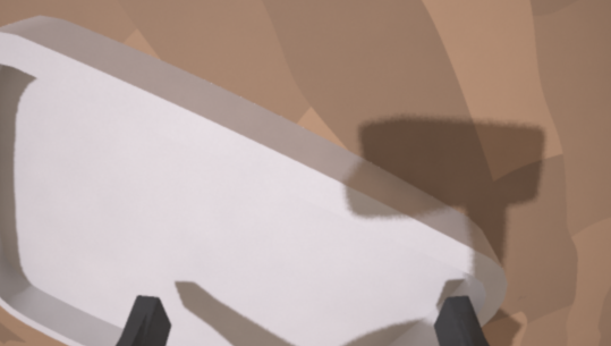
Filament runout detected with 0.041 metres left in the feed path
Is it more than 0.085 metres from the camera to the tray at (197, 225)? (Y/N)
Y.
